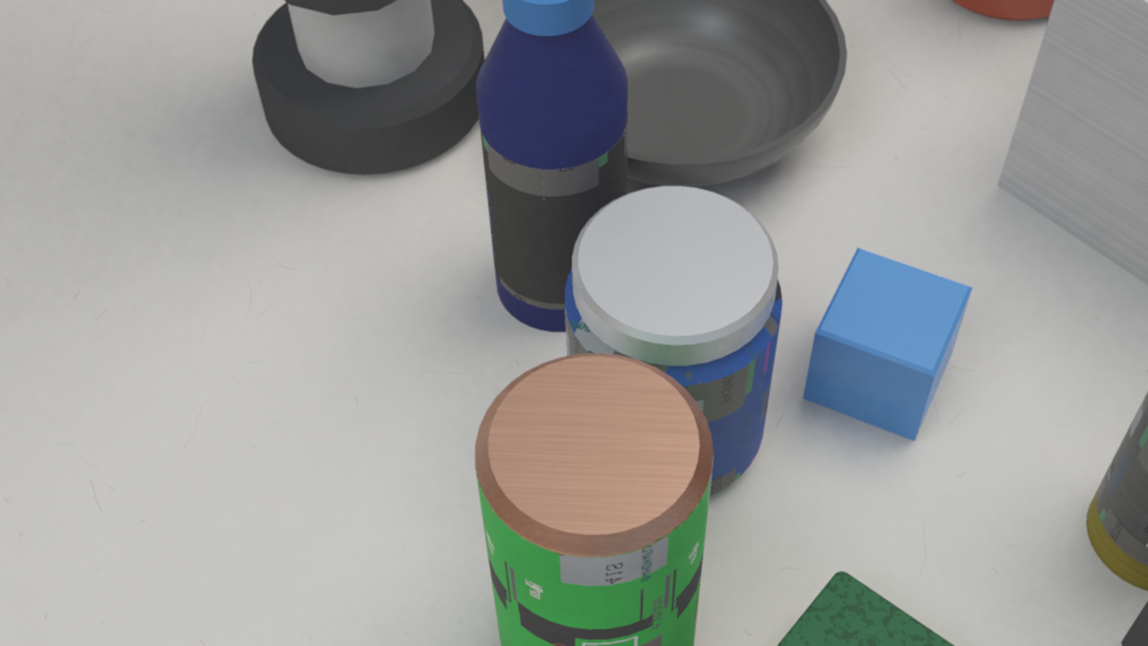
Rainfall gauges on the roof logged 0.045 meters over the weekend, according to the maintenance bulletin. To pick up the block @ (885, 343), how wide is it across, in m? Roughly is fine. 0.05 meters
